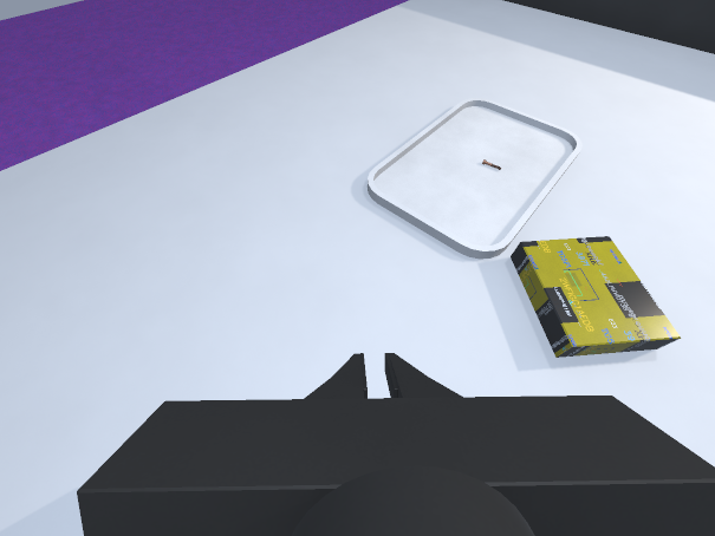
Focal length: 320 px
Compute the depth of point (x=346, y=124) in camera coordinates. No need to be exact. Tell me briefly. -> The distance from the camera to point (x=346, y=124) is 0.38 meters.
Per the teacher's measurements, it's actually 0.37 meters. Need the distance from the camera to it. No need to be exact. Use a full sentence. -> Relative to the camera, point (x=346, y=124) sits at a depth of 0.37 meters.
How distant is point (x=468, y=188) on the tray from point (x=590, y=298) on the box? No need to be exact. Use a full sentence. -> From point (x=590, y=298) on the box to point (x=468, y=188) on the tray it is 0.14 meters.
